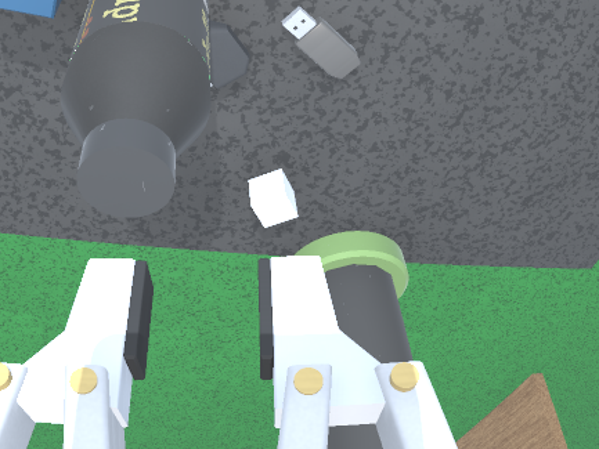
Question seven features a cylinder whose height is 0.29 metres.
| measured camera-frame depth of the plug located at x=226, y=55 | 0.28 metres |
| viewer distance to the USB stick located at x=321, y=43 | 0.28 metres |
